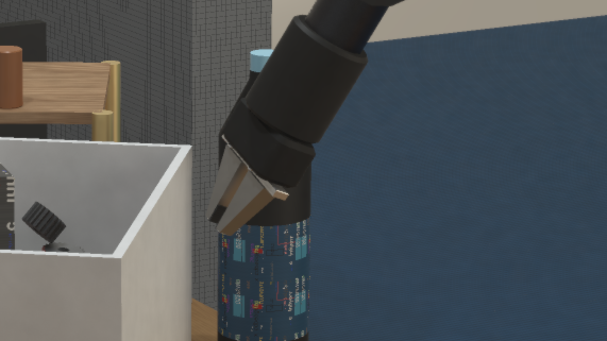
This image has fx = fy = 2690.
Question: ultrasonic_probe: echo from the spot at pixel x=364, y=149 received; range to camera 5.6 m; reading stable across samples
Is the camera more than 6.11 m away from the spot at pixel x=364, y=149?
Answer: No.

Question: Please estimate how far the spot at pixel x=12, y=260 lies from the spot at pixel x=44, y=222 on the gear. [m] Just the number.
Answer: 0.23

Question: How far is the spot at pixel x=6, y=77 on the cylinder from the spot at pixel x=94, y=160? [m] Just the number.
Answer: 0.11

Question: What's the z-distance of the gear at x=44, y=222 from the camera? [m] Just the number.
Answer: 2.05

